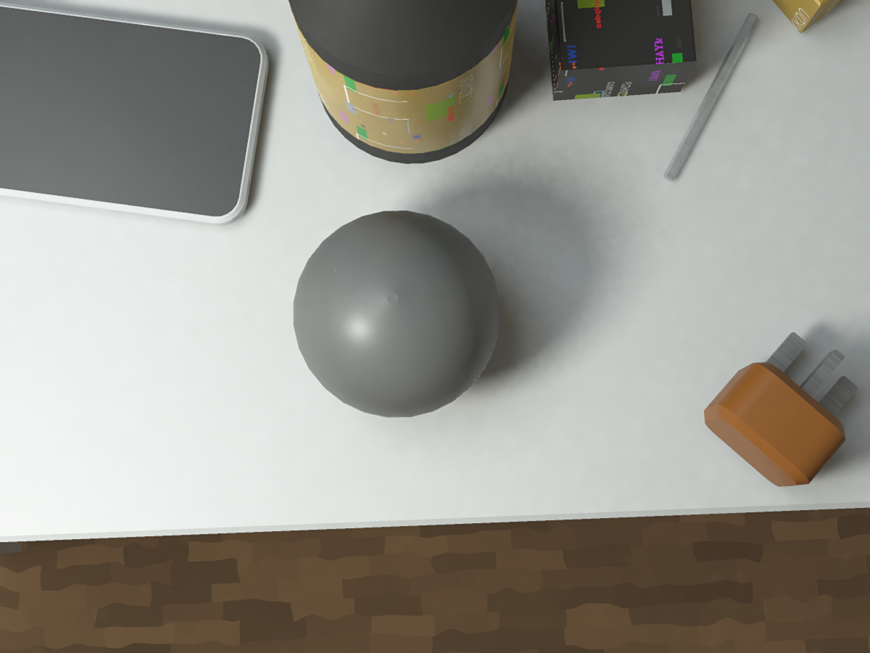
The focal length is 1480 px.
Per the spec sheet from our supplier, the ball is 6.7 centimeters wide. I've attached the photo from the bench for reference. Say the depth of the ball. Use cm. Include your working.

Physical span = 6.7 cm (your figure)
Endpoints: (293, 313), (499, 313)
Apparent span = 499 − 293 = 206 px
Depth = focal length × physical span / apparent span = 1480 × 6.7 / 206 = 48.1 cm
